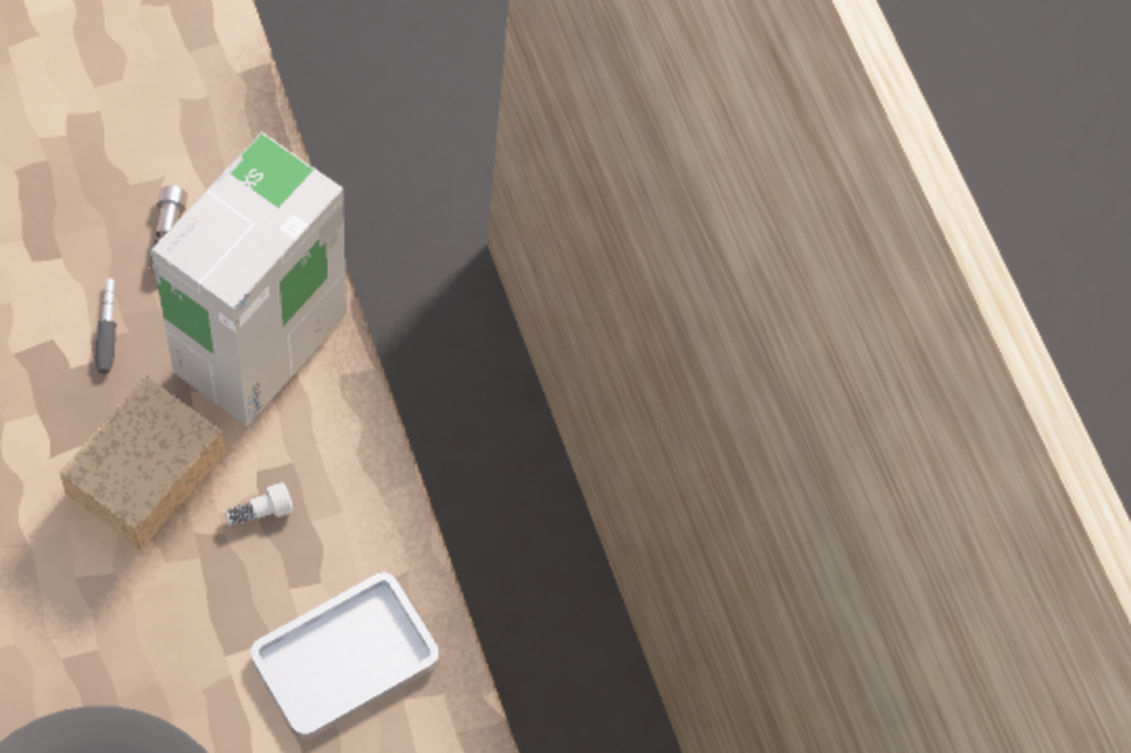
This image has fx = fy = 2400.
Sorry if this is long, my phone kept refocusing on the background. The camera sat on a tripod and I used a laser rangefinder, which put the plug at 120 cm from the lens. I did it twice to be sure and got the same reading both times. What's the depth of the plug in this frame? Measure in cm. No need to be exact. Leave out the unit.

120

